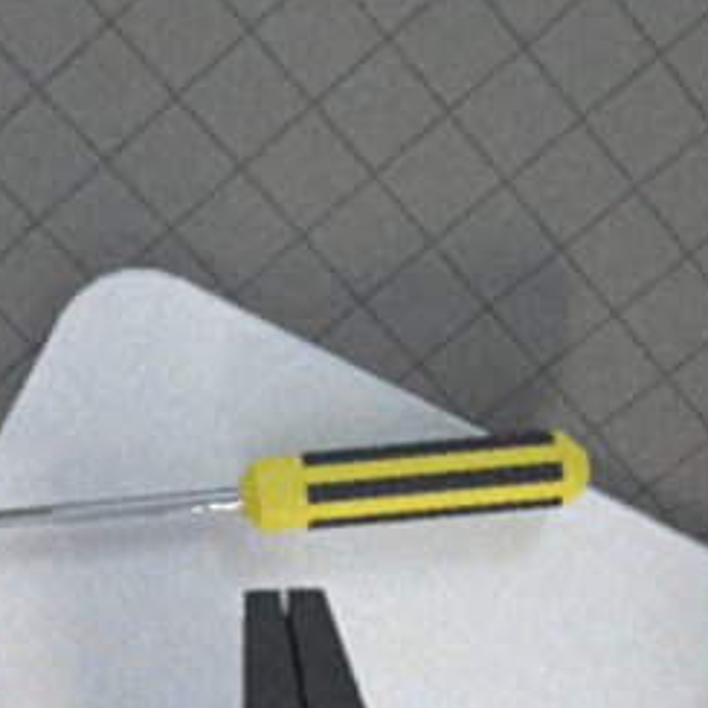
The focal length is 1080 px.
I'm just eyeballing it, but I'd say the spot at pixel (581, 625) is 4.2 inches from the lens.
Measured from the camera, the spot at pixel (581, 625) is 7.8 inches away.
